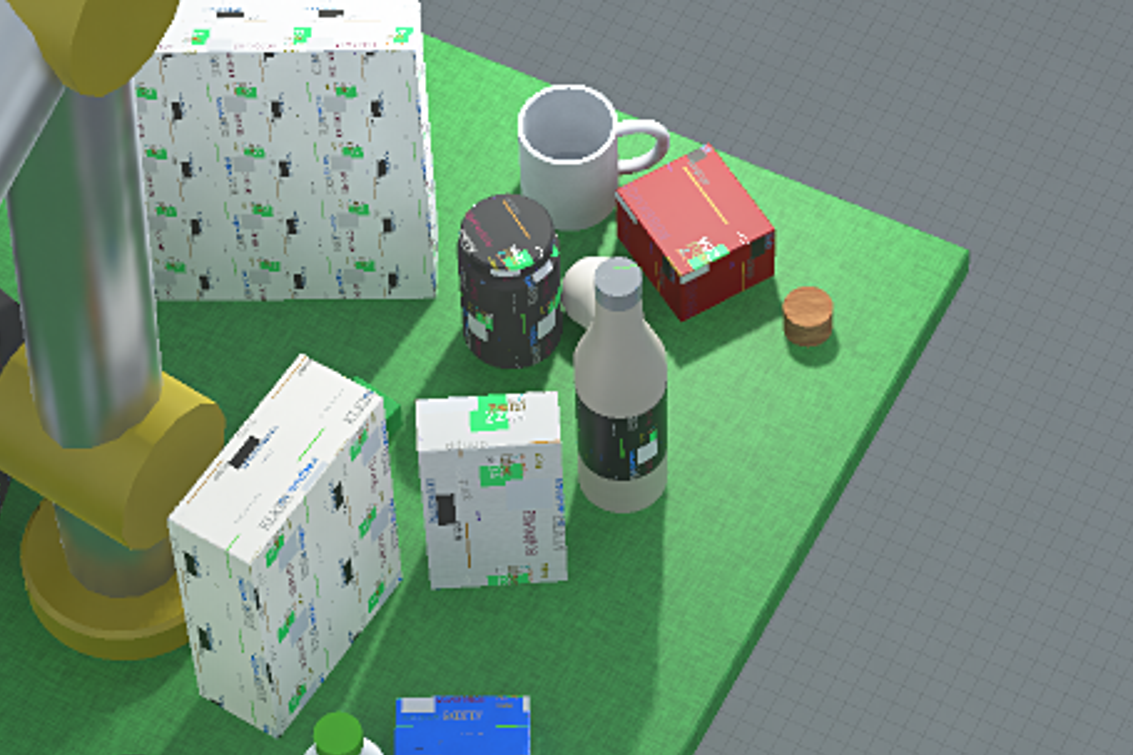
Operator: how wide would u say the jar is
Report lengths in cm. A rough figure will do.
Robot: 7 centimeters
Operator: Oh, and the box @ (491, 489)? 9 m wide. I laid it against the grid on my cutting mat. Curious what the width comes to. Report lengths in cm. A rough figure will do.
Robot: Roughly 9 centimeters. The 9 m figure must have the wrong number or unit.
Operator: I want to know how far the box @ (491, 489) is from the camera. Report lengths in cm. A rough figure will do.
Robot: 295 centimeters
